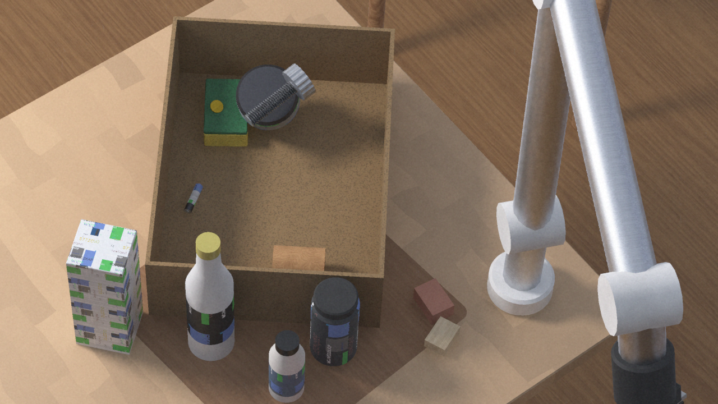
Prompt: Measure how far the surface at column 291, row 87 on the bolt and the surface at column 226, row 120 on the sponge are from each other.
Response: Around 0.12 m.

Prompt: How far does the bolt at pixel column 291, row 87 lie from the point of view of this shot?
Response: Around 3.1 m.

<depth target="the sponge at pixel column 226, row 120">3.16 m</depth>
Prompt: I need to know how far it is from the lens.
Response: 3.16 m.

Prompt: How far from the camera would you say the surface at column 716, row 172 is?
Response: Around 3.96 m.

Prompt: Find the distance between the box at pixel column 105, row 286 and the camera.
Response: Around 2.86 m.

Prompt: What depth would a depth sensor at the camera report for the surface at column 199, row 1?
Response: Around 4.13 m.

